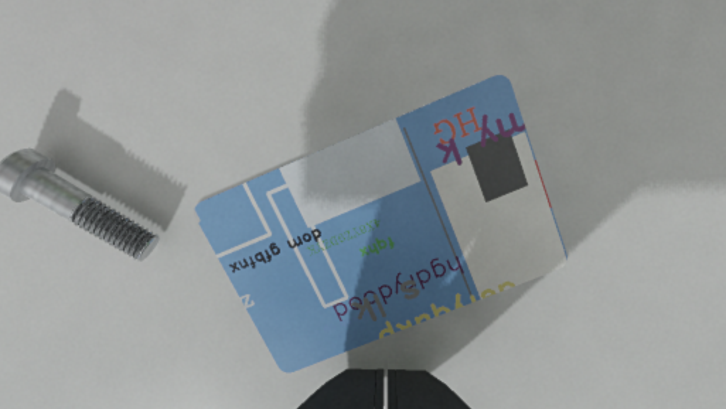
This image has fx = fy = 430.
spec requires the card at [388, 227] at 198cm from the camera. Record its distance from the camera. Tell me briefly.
Roughly 11cm.

